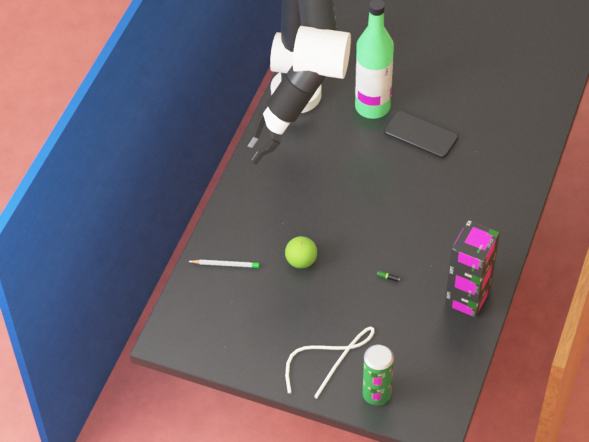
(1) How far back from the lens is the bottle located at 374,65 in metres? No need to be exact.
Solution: ~3.1 metres.
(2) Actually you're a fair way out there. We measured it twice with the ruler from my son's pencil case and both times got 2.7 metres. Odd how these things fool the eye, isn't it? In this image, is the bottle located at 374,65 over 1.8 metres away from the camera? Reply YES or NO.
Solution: YES.
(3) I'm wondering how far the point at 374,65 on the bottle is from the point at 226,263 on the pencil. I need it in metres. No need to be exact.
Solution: ~0.5 metres.
